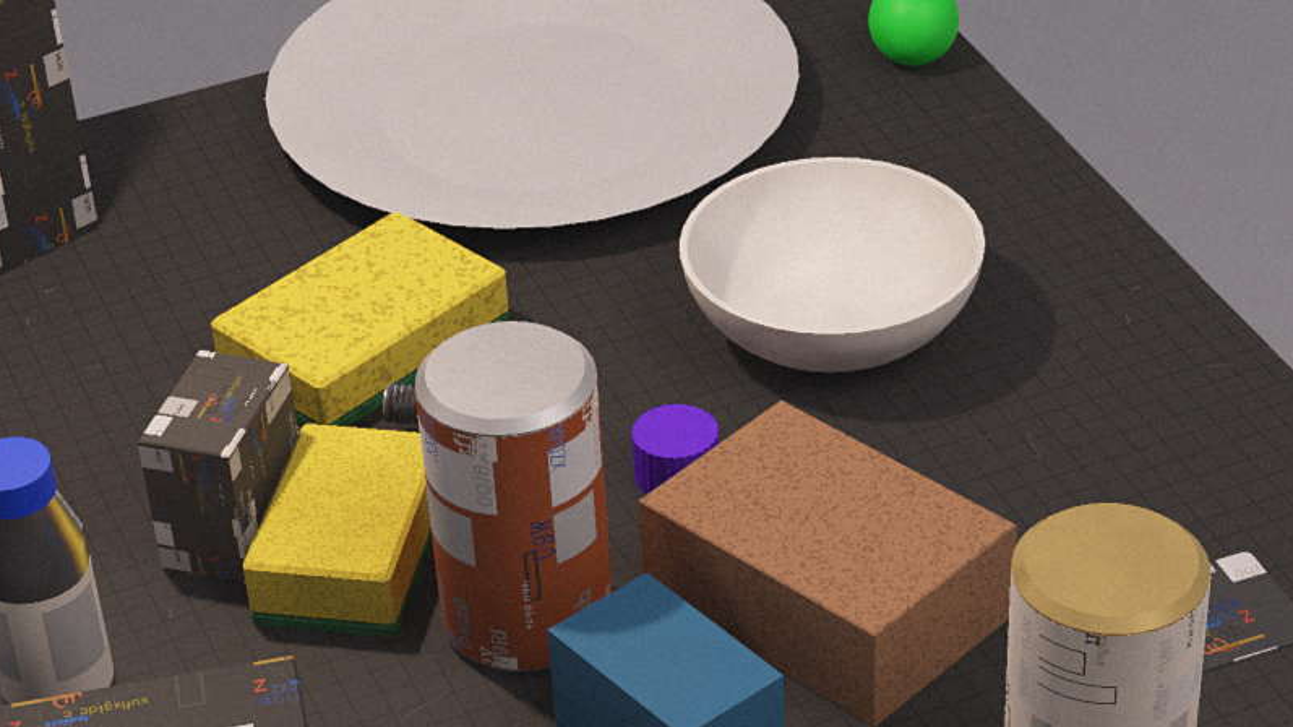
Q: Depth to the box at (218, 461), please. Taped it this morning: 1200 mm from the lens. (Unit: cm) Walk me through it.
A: Depth = 120.0 cm, as given
No estimate is needed, so the answer is 120.0 cm.
